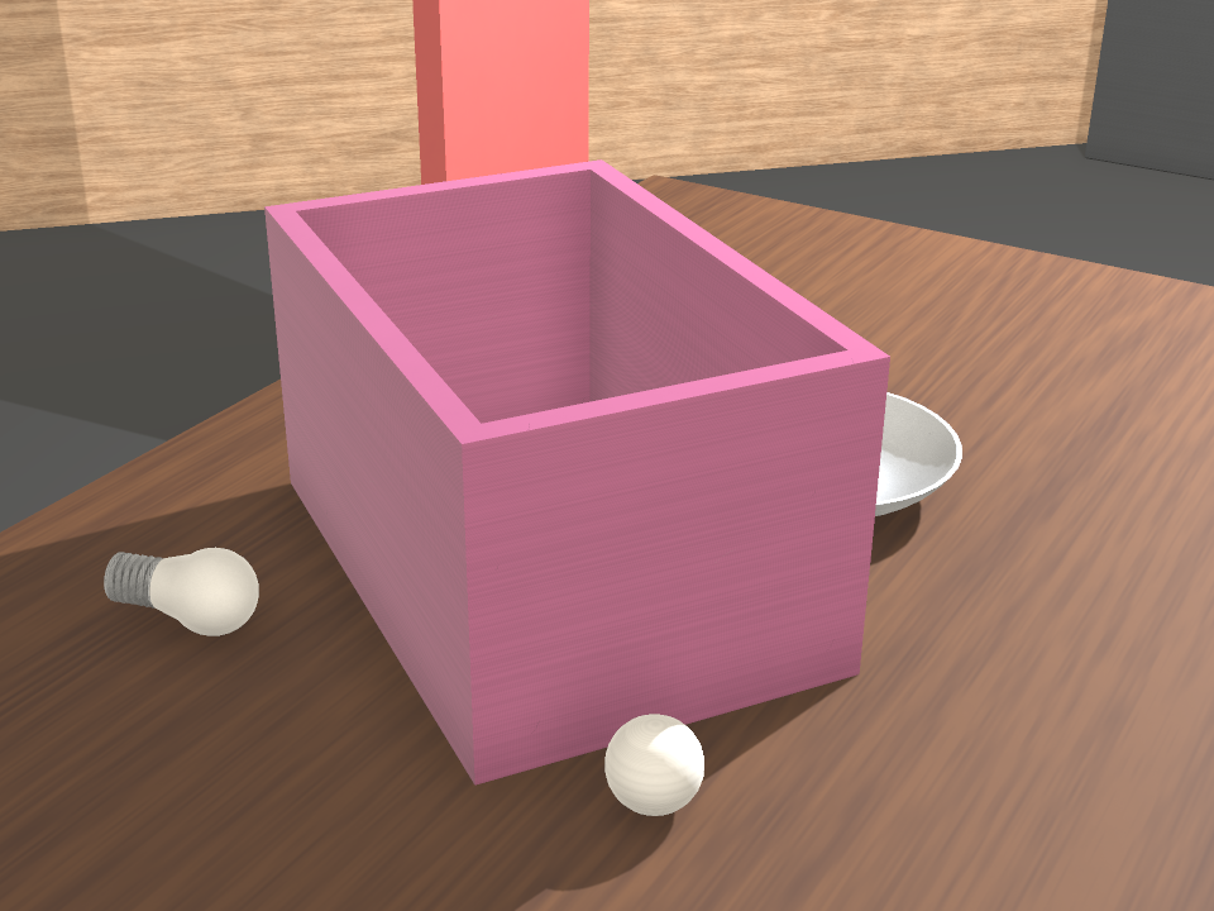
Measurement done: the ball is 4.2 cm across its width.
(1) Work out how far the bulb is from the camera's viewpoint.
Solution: roughly 80.9 cm
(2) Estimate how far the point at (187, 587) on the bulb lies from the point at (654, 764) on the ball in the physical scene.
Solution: roughly 26.3 cm
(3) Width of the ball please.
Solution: 4.2 cm
